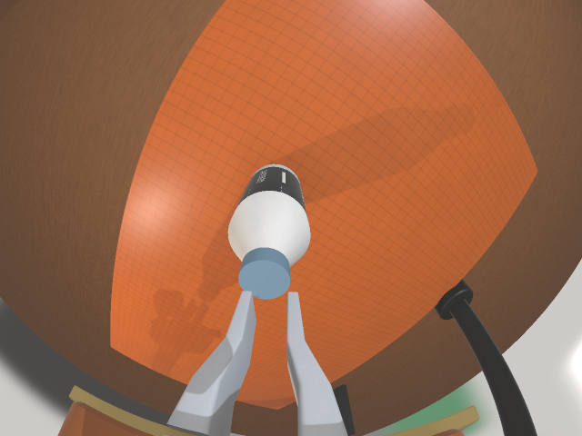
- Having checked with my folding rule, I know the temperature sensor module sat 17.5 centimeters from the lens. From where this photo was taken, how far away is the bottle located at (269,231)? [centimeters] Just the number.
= 14.6
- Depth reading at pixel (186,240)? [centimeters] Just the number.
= 30.7
